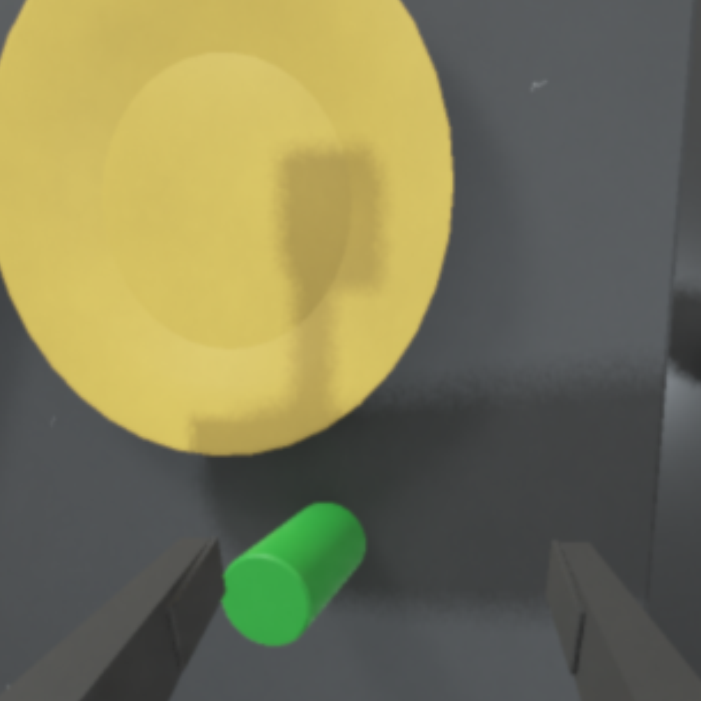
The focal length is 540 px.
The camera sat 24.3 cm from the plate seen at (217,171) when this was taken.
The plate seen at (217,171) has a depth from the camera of 24.3 cm.
